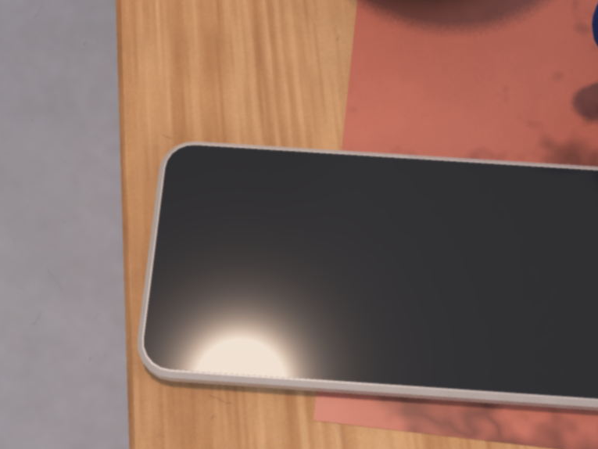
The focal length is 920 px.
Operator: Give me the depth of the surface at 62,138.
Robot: 1065 millimeters
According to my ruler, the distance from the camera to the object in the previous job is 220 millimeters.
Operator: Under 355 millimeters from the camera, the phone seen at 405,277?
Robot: Yes
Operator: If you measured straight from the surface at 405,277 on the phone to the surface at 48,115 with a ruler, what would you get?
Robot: 887 millimeters
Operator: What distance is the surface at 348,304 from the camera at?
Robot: 260 millimeters
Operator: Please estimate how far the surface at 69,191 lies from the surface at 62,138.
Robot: 68 millimeters
